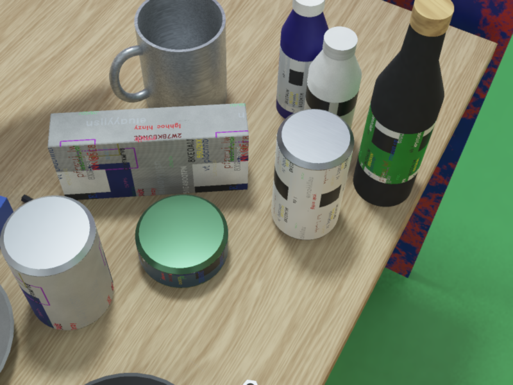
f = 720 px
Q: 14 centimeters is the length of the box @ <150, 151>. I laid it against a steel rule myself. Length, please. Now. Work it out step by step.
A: Actual span = 14.0 cm (as stated)
There's nothing to calculate: the length is 14.0 cm.
